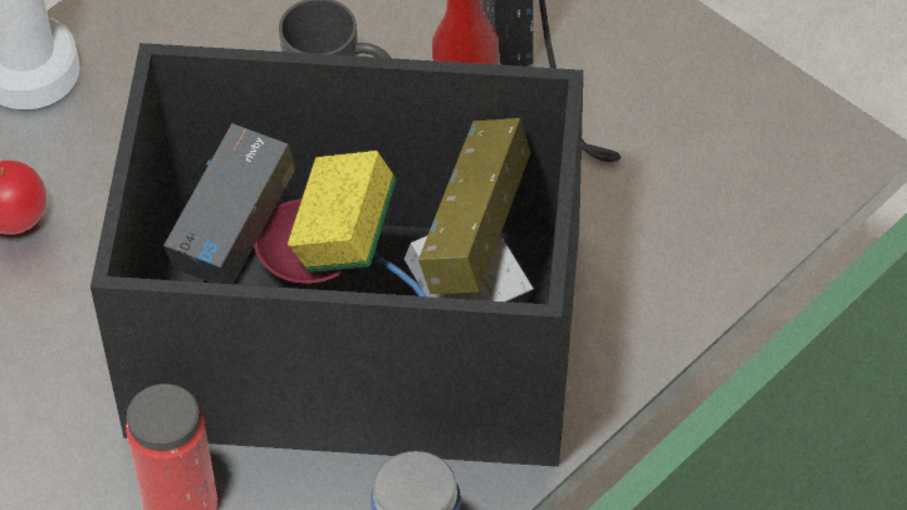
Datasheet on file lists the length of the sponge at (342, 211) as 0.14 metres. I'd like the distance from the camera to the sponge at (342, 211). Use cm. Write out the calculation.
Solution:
True size ≈ 14.0 cm, as given
Edge pixels: (324, 269), (360, 152)
Size in the image = sqrt((360 - 324)^2 + (269 - 152)^2) = 122 px
Focal length ≈ 2770 px
Distance from the camera = focal length * true size / size in the image = 2770 * 14.0 / 122 = 317.9 cm
